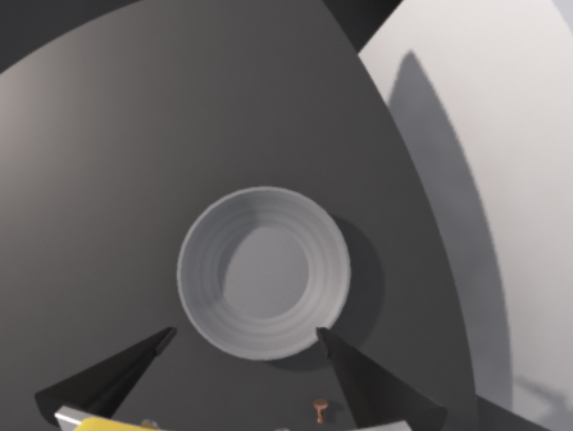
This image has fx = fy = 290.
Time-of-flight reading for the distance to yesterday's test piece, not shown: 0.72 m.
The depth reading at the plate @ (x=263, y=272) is 0.25 m.
